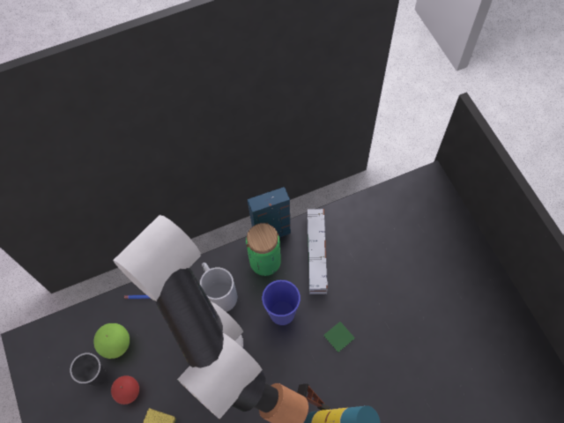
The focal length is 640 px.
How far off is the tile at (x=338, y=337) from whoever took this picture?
148.2 centimetres
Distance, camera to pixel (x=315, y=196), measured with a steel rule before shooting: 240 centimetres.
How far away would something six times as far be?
1440 centimetres
